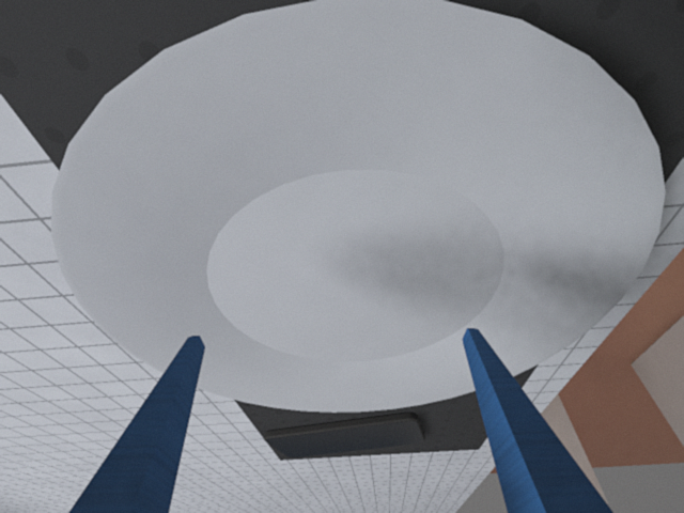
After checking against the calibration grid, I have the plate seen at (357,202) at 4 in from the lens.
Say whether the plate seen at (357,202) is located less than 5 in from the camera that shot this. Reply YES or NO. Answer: YES
